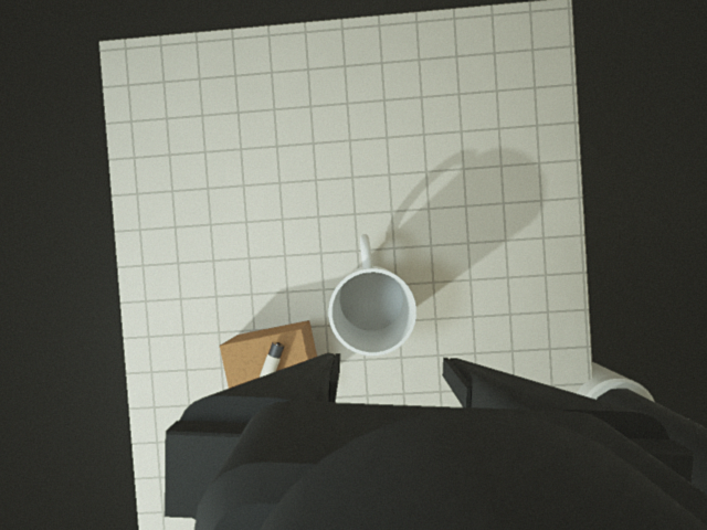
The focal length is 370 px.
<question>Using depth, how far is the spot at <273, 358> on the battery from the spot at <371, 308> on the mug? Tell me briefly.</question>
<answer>Close to 13.5 centimetres.</answer>
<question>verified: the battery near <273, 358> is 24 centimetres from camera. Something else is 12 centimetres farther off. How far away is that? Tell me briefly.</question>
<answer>That would be 36 centimetres.</answer>
